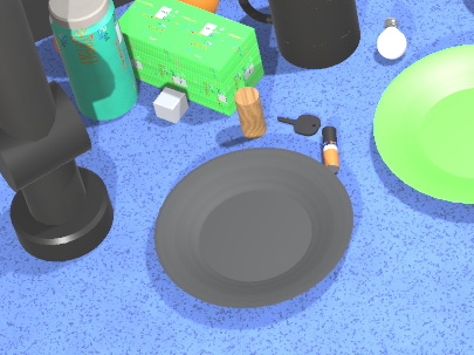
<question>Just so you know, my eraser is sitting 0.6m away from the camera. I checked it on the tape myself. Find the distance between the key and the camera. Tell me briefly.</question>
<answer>About 1.87m from the camera.</answer>
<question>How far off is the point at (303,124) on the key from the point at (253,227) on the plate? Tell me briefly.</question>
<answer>Looks like 0.13m.</answer>
